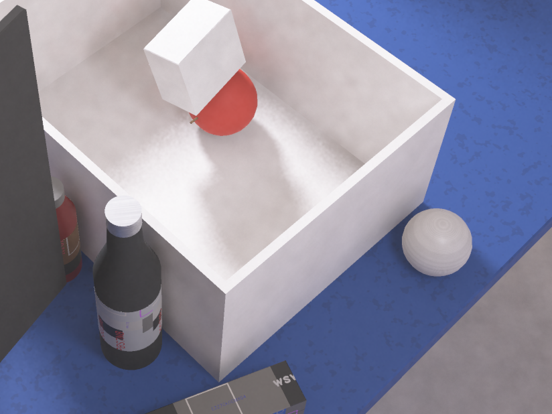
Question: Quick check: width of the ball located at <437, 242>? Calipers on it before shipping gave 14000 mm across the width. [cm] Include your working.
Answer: 14000 mm can't be right, so I'll go by the picture.
Distance from the camera ≈ 110.3 cm
Edge pixels: (402, 242), (471, 242)
Apparent size = 471 − 402 = 69 px
Focal length ≈ 1140 px
Actual size = distance from the camera × apparent size ÷ focal length = 110.3 × 69 ÷ 1140 = 6.7 cm
